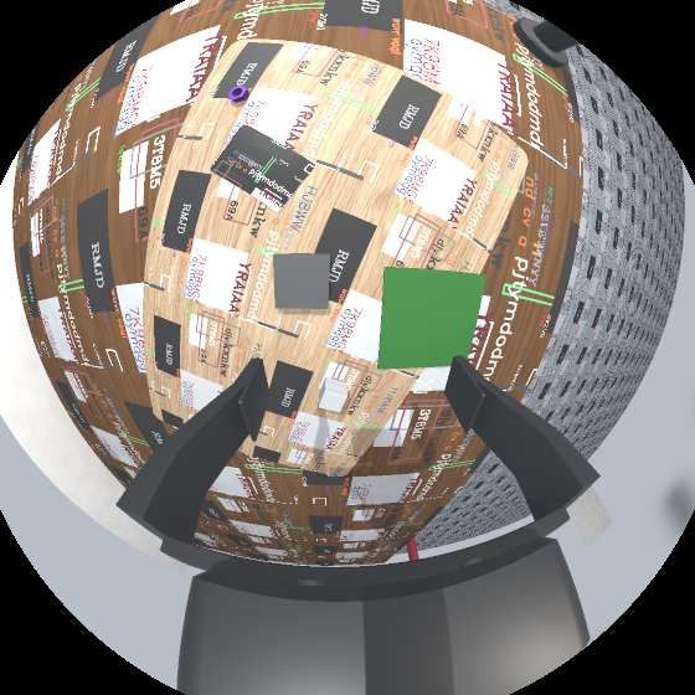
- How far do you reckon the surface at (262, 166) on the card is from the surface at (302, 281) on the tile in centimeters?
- around 11.3 cm
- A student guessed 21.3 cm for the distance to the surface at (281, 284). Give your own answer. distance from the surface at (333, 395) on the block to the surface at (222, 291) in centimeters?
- around 15.5 cm
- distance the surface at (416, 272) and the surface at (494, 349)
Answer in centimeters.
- around 14.8 cm
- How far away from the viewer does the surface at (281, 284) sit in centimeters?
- around 20.2 cm
